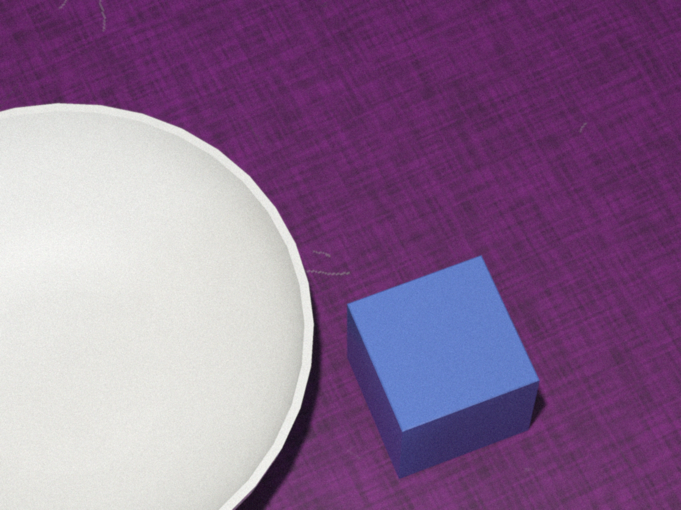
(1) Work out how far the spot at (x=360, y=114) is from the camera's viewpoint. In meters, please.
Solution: 0.797 metres
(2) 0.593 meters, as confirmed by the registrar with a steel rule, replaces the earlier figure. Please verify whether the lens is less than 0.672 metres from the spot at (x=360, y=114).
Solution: Yes
